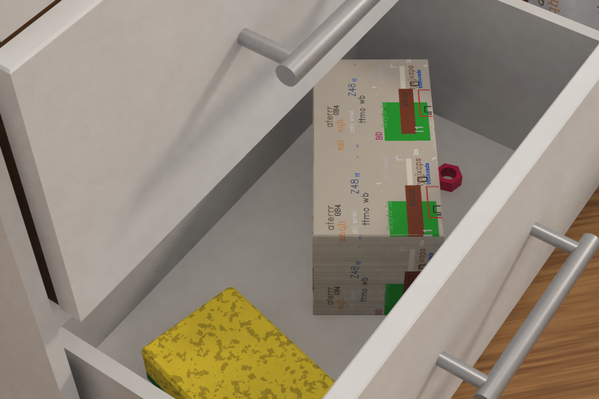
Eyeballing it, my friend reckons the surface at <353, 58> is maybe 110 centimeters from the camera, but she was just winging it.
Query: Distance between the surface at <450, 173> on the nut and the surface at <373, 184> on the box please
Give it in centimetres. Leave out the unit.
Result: 11.8
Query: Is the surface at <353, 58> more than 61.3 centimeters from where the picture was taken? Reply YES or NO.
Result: YES
